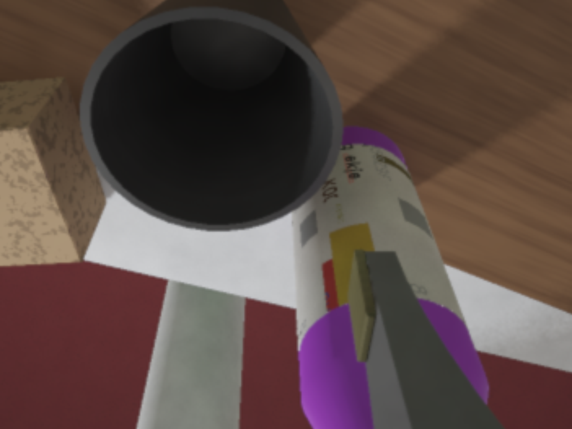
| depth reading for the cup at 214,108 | 8.3 inches |
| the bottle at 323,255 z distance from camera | 7.4 inches |
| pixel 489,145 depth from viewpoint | 9.8 inches |
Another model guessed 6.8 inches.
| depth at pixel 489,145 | 9.8 inches |
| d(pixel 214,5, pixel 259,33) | 3.2 inches |
